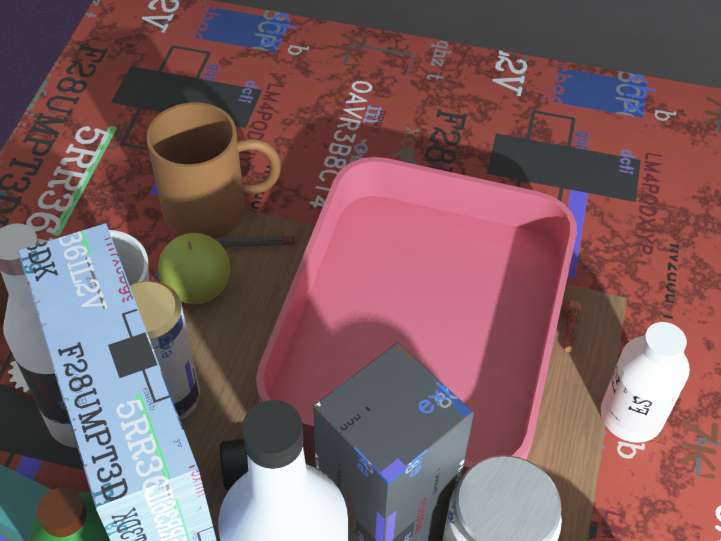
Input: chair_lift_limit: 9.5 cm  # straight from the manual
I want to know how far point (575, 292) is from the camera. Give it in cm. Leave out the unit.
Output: 94.7
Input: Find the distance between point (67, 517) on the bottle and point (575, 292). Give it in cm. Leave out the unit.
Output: 48.4
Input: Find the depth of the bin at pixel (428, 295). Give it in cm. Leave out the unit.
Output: 93.9
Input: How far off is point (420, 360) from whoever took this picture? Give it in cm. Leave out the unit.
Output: 89.9
